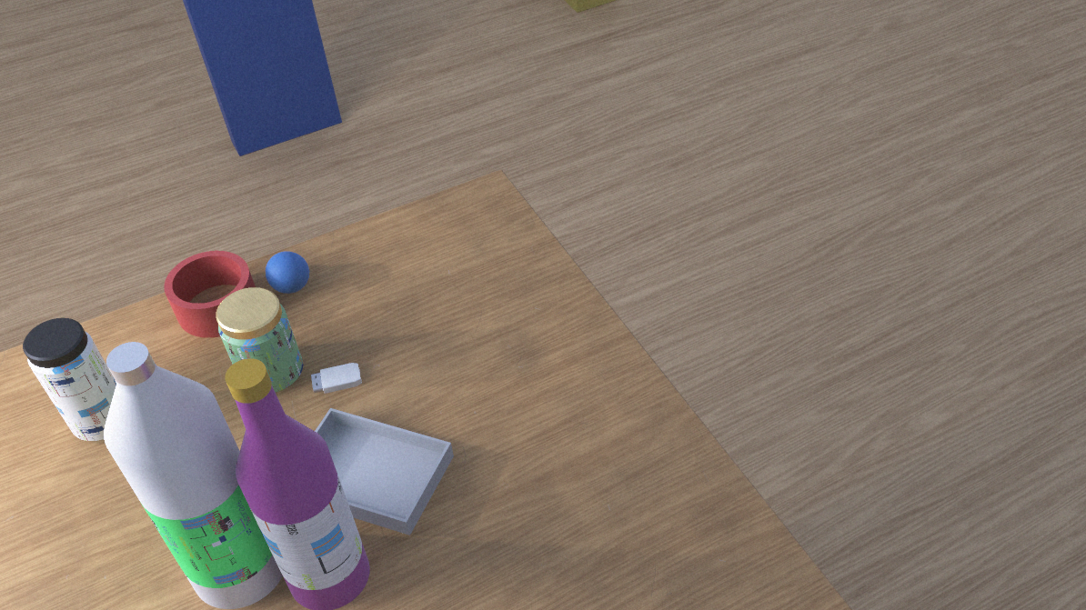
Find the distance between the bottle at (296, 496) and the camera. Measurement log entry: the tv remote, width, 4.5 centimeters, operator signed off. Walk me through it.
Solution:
Physical span ≈ 7.3 cm
Edges: (248, 503), (333, 463)
Apparent span = √((333 - 248)² + (503 - 463)²) = 94 px
Focal length ≈ 1090 px
Depth = focal length · physical span / apparent span = 1090 · 7.3 / 94 = 84.6 cm
